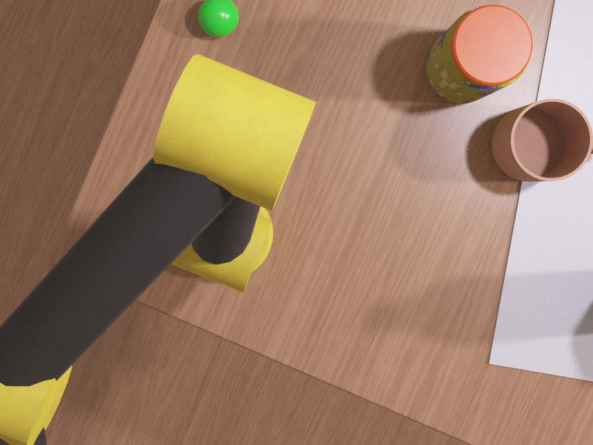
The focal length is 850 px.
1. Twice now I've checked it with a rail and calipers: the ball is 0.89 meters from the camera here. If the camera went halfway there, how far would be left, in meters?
0.445 meters
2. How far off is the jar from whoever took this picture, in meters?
About 0.788 meters
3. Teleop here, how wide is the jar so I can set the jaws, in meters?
About 0.079 meters
